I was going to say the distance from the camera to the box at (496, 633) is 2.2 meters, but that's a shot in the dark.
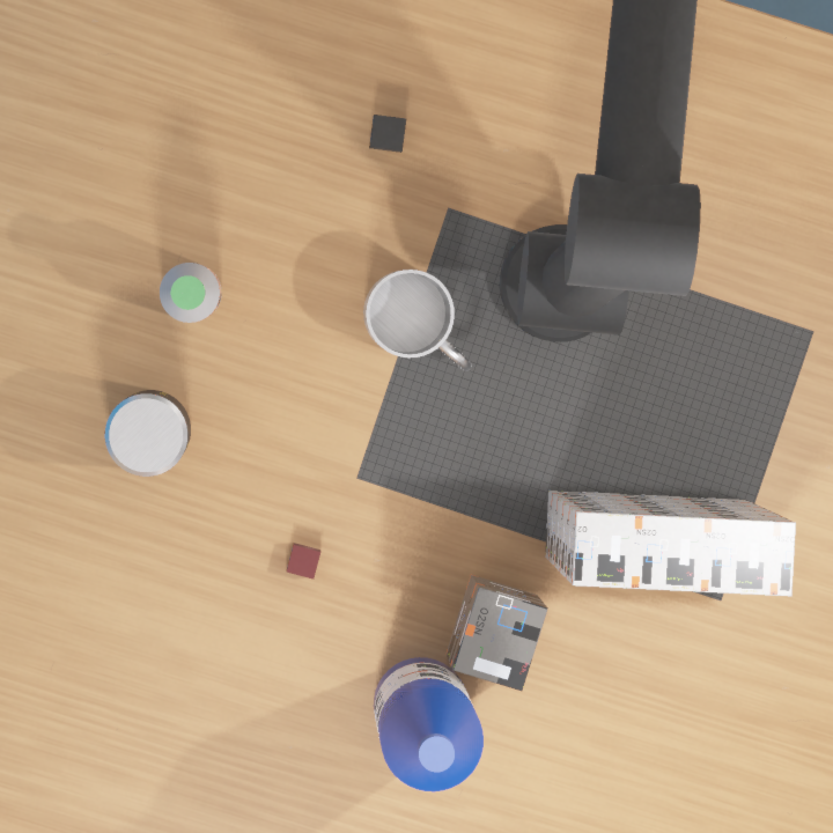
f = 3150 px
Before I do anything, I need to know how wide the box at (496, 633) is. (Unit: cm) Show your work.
Depth ≈ 280.8 cm
Endpoints: (456, 620), (535, 645)
Apparent size = √((535 - 456)² + (645 - 620)²) = 83 px
Physical size = depth · apparent size / focal length = 280.8 · 83 / 3150 = 7.4 cm
